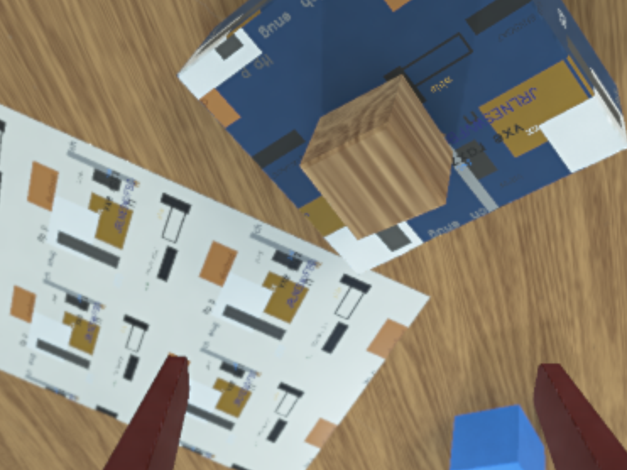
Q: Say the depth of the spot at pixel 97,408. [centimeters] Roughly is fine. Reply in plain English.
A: Maybe 49 cm.
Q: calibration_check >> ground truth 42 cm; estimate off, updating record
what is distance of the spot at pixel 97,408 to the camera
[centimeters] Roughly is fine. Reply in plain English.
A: That's 42 cm.
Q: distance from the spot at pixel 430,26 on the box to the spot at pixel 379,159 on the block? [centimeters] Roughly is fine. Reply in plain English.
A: 4 cm
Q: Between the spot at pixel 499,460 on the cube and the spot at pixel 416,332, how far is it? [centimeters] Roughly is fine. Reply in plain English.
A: It comes to 6 cm.
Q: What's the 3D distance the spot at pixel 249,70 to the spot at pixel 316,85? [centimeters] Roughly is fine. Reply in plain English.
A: It comes to 2 cm.
